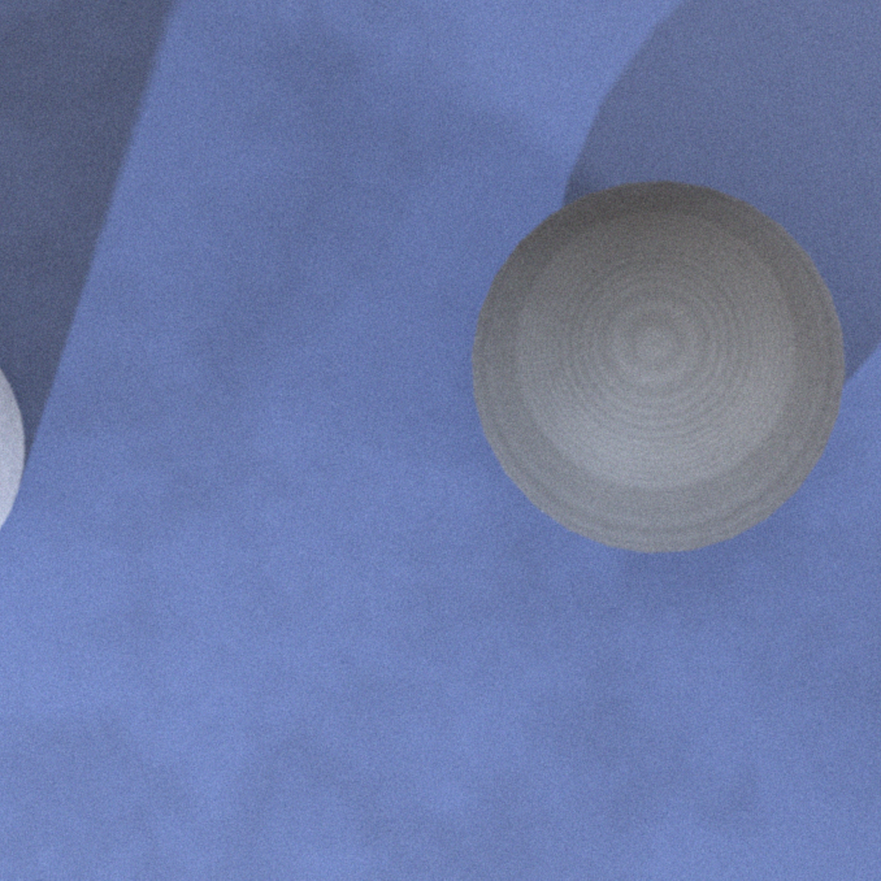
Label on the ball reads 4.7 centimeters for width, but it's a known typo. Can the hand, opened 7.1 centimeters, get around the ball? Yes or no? Yes.
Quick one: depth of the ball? 34.2 centimeters.
